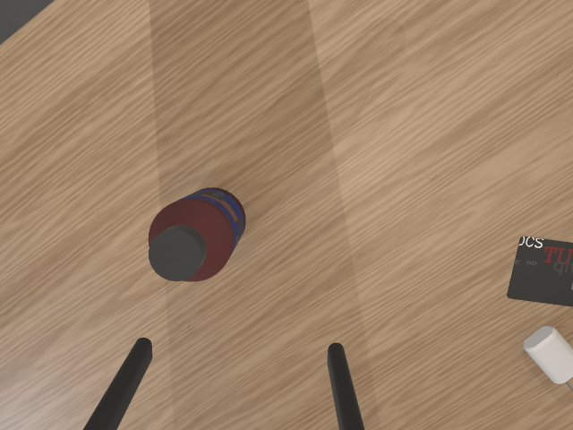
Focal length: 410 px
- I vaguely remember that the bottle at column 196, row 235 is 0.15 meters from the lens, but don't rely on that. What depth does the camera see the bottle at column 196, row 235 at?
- about 0.24 meters
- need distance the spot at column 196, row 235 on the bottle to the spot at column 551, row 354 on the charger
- about 0.3 meters
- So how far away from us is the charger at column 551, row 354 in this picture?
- about 0.34 meters
